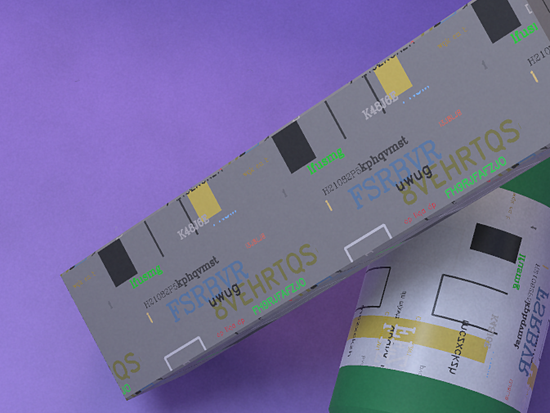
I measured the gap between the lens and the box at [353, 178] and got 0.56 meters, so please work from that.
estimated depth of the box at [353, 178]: 0.56 meters
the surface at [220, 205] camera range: 0.586 meters
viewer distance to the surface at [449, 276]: 0.587 meters
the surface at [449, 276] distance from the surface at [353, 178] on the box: 0.048 meters
